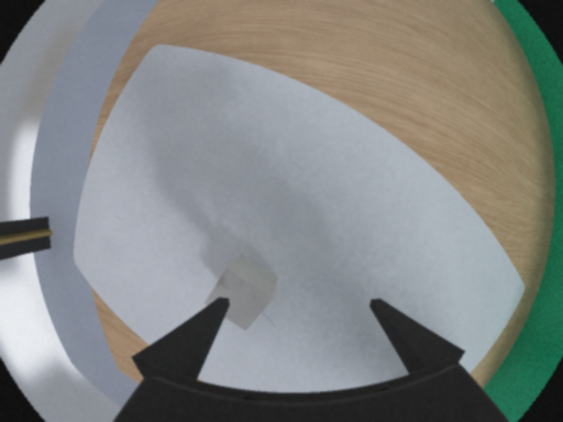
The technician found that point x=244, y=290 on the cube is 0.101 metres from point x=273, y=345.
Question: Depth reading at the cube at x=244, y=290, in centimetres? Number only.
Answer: 13.5

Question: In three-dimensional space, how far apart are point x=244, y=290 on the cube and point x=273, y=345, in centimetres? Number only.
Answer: 10.1

